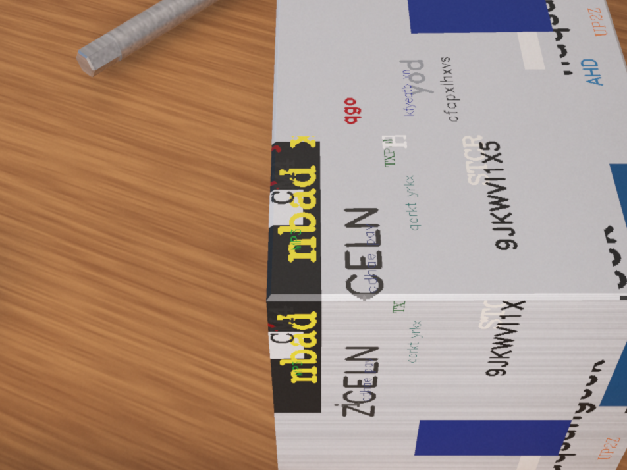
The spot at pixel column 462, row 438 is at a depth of 7.5 inches.
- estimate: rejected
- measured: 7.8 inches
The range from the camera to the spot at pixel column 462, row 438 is 7.8 inches.
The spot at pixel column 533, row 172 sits 7.1 inches from the camera.
